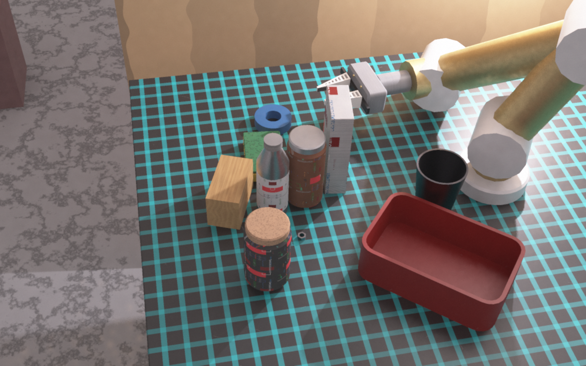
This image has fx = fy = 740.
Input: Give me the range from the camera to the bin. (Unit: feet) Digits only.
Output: 4
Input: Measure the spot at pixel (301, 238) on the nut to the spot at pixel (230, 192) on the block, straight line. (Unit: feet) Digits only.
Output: 0.5
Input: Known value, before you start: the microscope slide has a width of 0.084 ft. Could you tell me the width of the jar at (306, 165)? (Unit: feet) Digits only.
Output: 0.2
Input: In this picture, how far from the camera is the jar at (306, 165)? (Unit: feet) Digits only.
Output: 4
